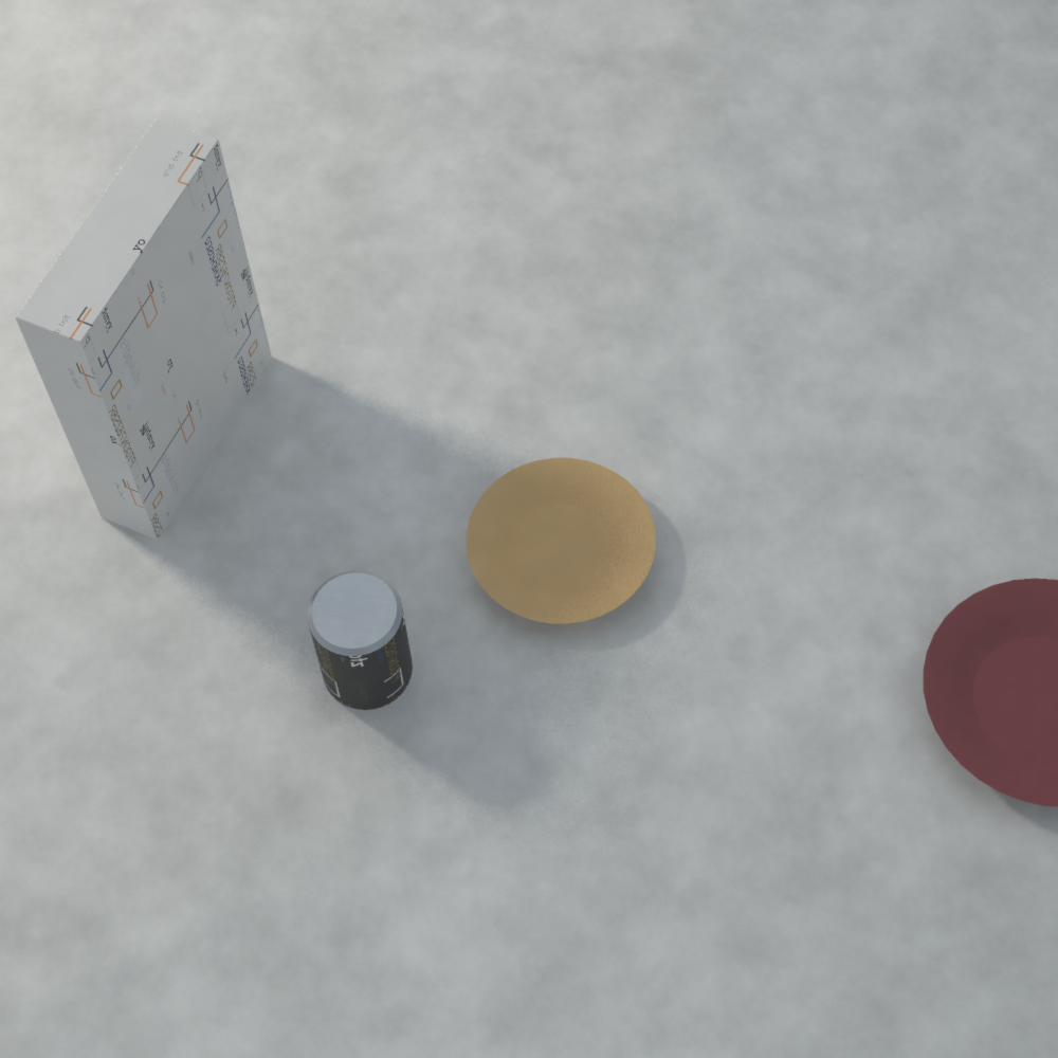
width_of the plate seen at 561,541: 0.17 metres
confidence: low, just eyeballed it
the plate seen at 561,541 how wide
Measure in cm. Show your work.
Distance from the camera: about 166.8 cm
Edge pixels: (467, 540), (655, 540)
Apparent size = 655 - 467 = 188 px
Focal length: about 1990 px
Physical size = distance from the camera * apparent size / focal length = 166.8 * 188 / 1990 = 15.8 cm
